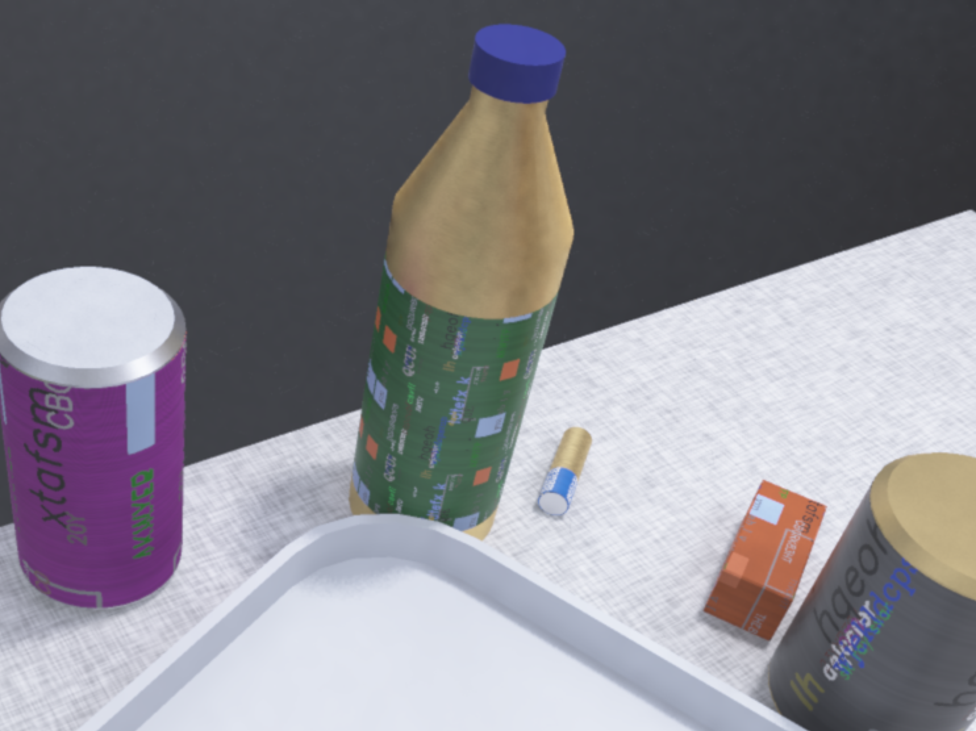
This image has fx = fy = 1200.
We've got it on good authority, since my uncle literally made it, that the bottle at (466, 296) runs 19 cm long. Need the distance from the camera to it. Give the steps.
True size = 19.0 cm (your figure)
Edge pixels: (422, 518), (522, 27)
Size in pixels = sqrt((522 - 422)**2 + (518 - 27)**2) = 501 px
Depth = focal length * true size / size in pixels = 1200 * 19.0 / 501 = 45.5 cm
